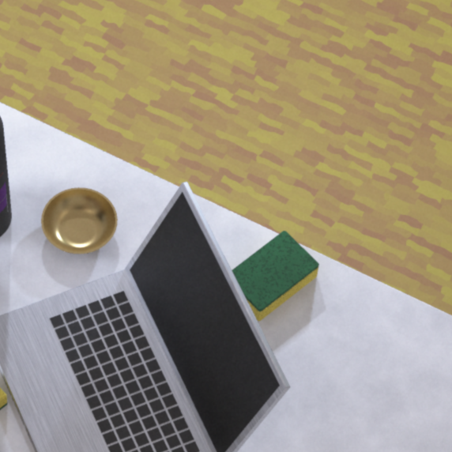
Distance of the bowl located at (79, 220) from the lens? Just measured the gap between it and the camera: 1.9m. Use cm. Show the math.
Depth ≈ 190.0 cm, as given
No estimate is needed, so the answer is 190.0 cm.
